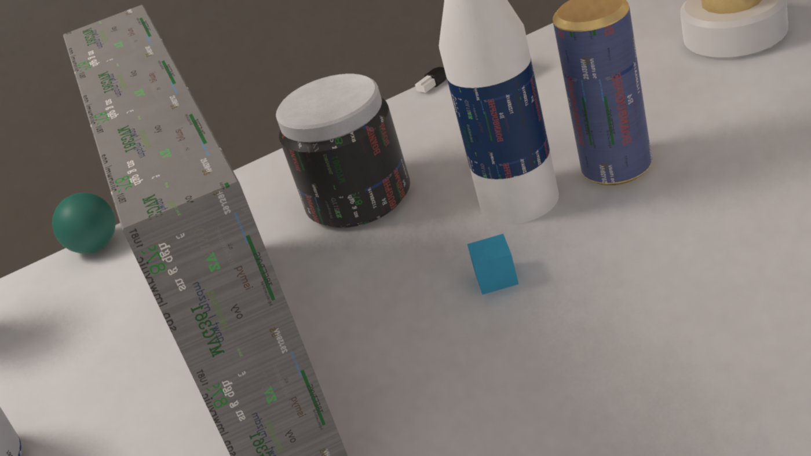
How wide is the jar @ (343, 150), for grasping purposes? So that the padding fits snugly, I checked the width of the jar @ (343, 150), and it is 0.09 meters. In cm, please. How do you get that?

True size = 9.0 cm (as stated)
So the width is 9.0 cm.
